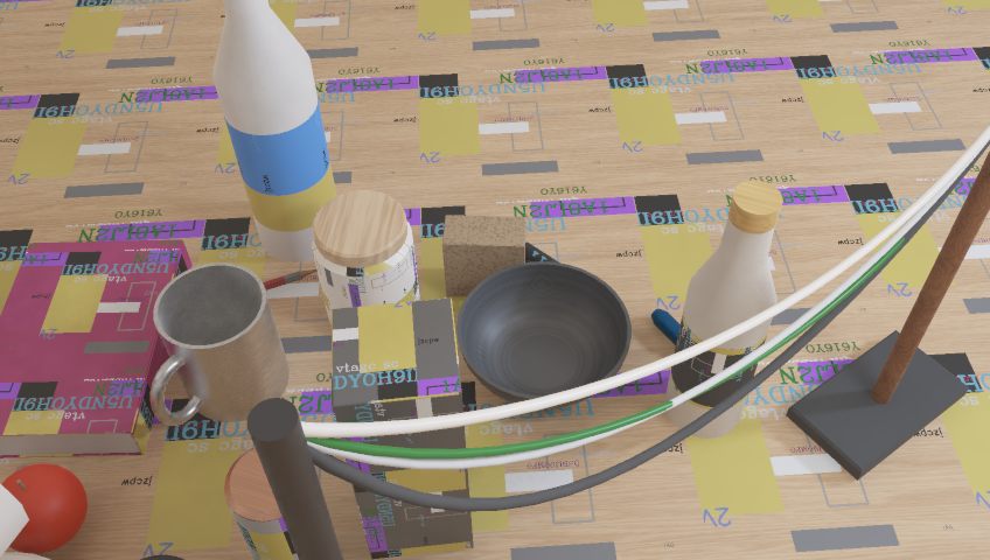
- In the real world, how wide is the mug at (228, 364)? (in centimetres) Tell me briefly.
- Edge to edge, the mug at (228, 364) spans 8.5 centimeters.
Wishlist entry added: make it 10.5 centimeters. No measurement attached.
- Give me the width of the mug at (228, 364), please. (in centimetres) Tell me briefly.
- The mug at (228, 364) measures 8.5 centimeters across.
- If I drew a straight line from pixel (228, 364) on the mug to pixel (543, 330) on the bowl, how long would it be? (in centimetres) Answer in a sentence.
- A straight line from pixel (228, 364) on the mug to pixel (543, 330) on the bowl would be 25.8 centimeters long.
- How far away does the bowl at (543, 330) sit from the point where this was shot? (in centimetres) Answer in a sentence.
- The camera sees the bowl at (543, 330) at a depth of 81.7 centimeters.
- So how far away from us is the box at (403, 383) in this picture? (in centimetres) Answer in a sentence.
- The distance from the camera to the box at (403, 383) is 55.1 centimeters.
